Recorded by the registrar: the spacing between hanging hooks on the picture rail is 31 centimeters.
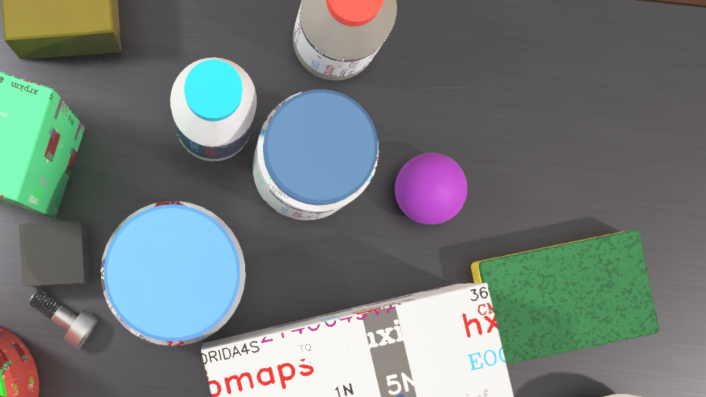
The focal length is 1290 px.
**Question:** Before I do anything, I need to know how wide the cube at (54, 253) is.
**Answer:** 3.9 centimeters

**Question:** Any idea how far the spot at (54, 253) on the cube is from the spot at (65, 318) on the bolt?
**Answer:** 4.4 centimeters

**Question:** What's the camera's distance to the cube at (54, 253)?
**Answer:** 75.6 centimeters

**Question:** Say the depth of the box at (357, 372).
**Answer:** 69.6 centimeters

